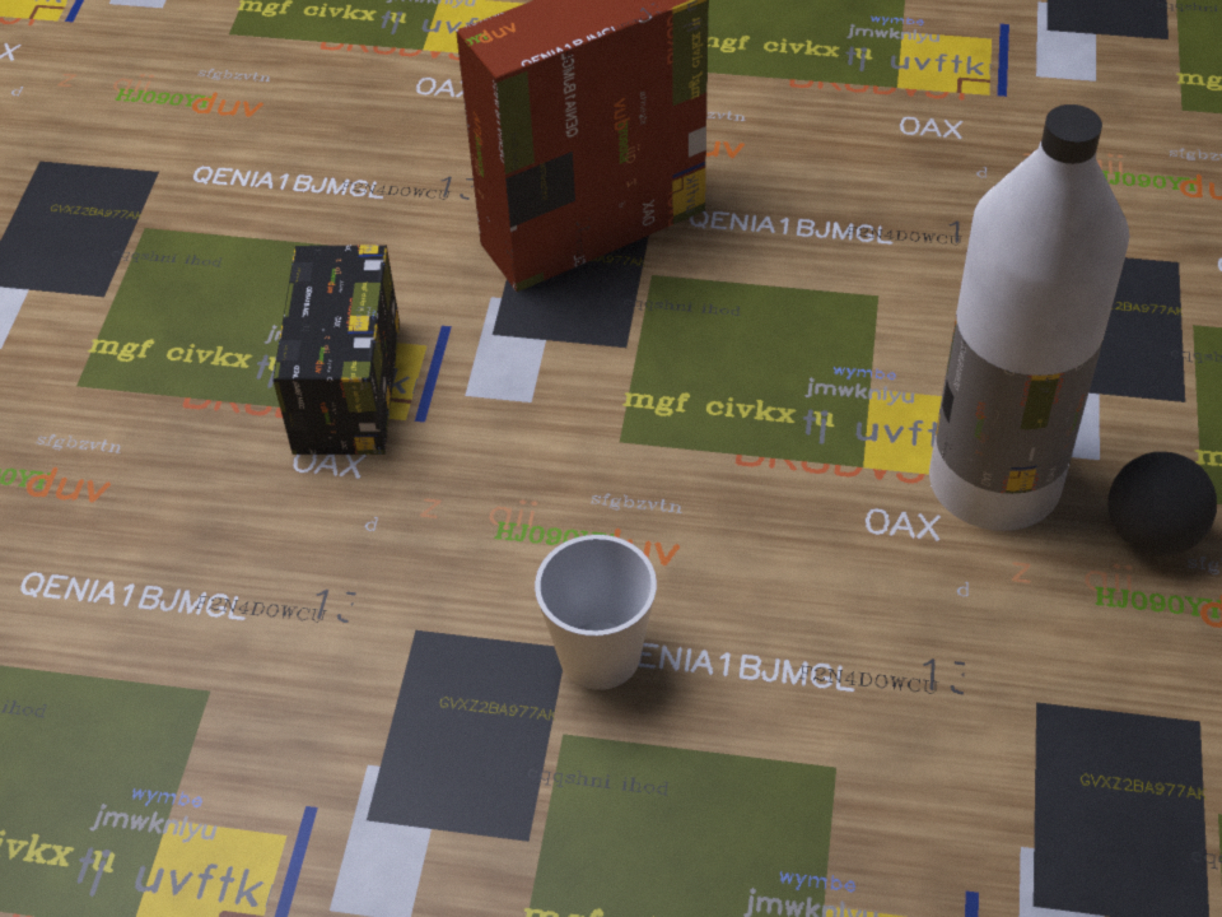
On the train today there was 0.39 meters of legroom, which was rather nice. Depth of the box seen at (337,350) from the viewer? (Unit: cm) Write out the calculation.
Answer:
Actual span ≈ 14.5 cm
Edge pixels: (324, 453), (348, 245)
Span in pixels = sqrt((348 - 324)^2 + (453 - 245)^2) = 209 px
Focal length ≈ 1860 px
Depth = focal length * actual span / span in pixels = 1860 * 14.5 / 209 = 129.0 cm
